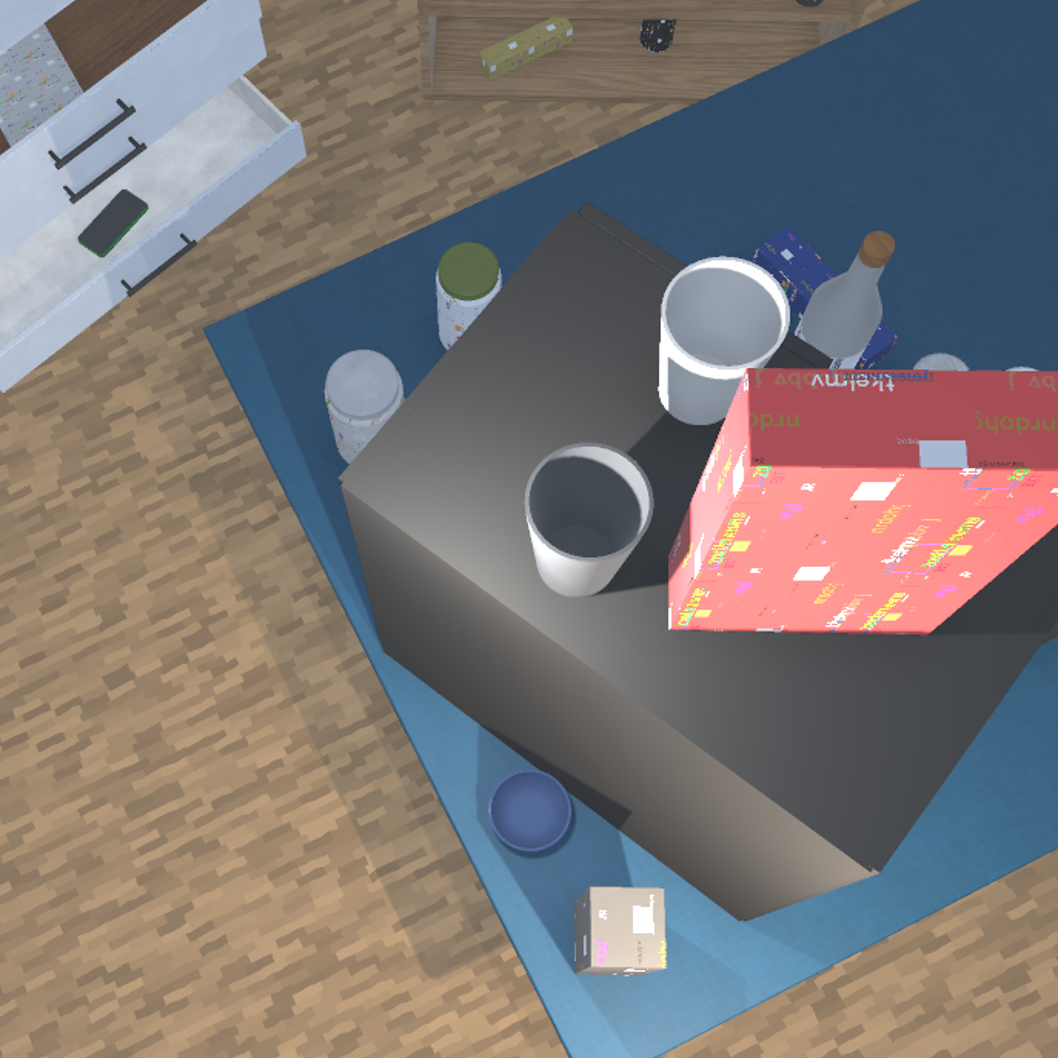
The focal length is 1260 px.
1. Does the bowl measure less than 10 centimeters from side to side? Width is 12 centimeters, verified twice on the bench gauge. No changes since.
no
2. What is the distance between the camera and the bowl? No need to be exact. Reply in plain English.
Along the camera's viewing axis, the bowl is 188 centimeters out.
